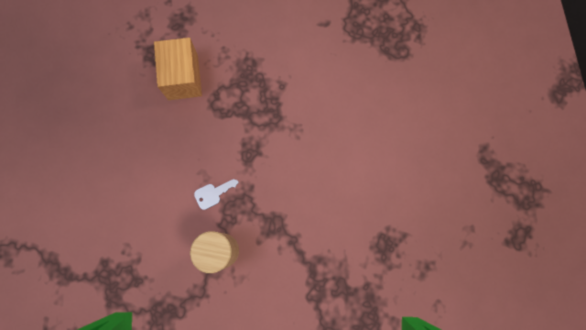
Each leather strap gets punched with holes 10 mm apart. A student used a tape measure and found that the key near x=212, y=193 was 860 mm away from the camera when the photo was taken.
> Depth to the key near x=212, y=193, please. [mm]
860 mm
